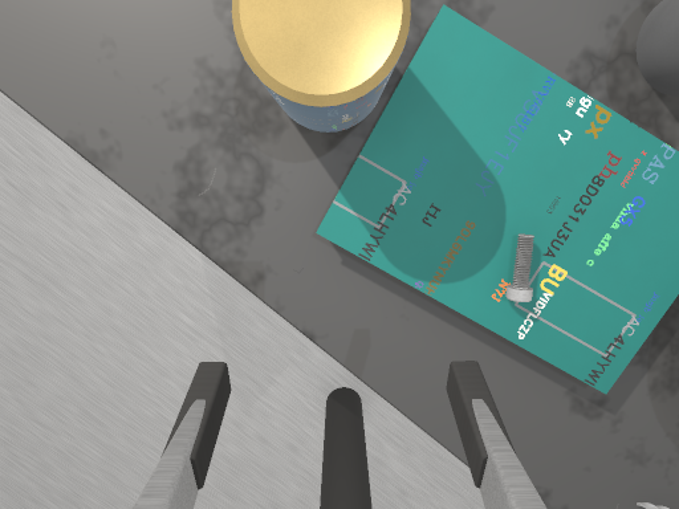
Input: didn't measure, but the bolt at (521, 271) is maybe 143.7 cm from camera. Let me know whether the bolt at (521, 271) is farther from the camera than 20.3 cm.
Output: yes
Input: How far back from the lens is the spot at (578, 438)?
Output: approx. 32.7 cm
